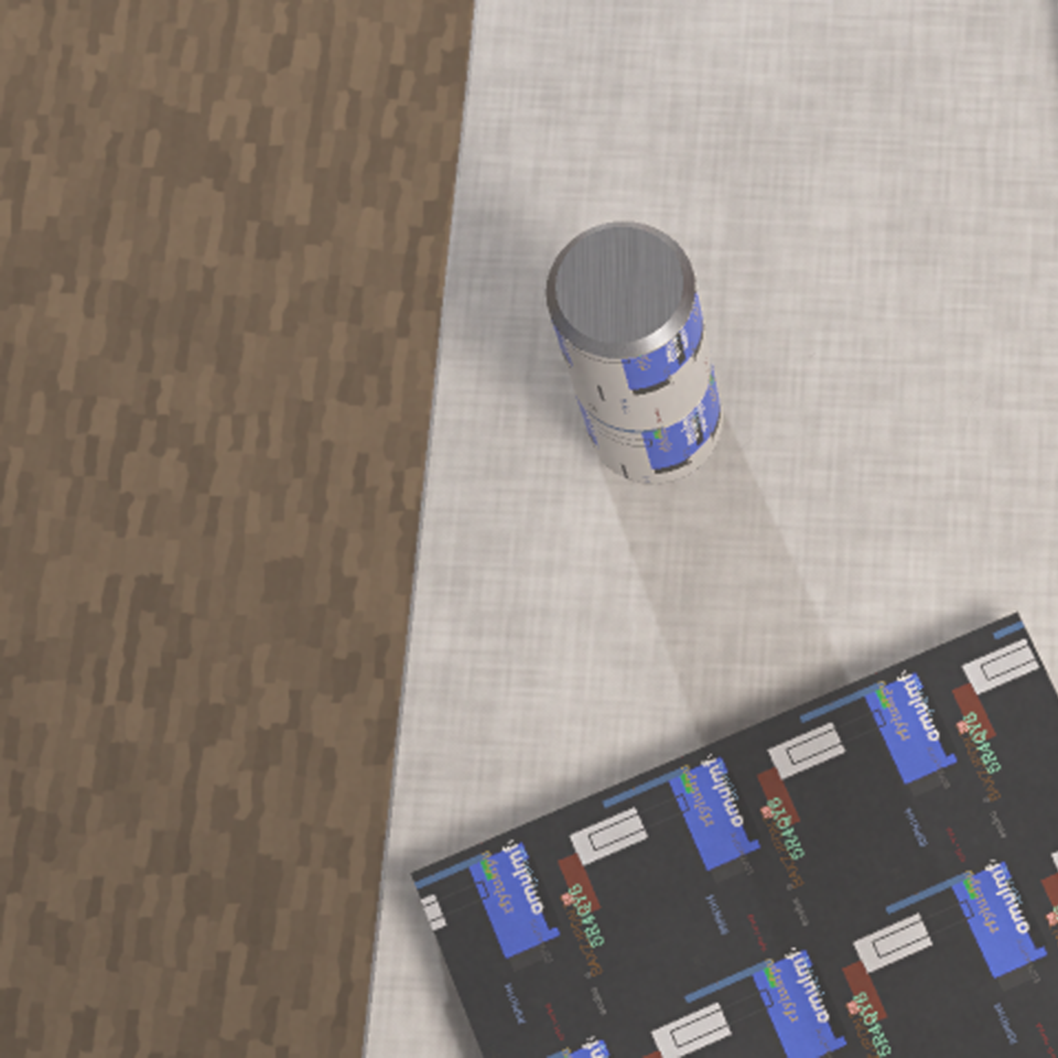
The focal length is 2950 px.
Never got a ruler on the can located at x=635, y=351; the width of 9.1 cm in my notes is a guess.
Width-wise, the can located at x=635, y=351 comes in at 5.1 cm.
